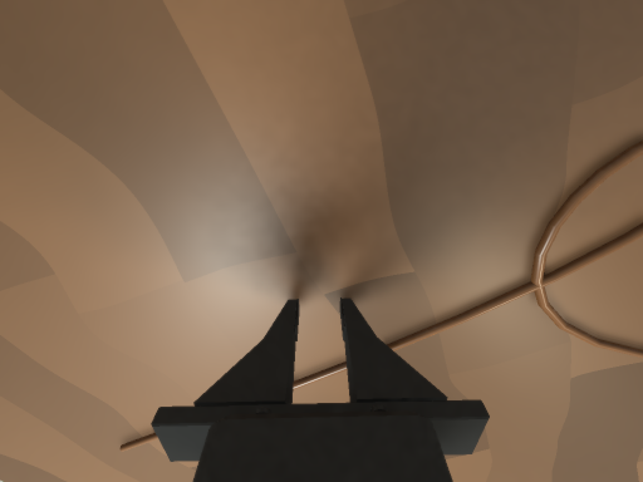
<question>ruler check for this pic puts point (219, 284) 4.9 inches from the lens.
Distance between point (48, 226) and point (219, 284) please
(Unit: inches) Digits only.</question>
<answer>2.6</answer>
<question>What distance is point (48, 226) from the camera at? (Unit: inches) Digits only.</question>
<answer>4.3</answer>
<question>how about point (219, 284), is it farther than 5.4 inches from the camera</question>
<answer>no</answer>
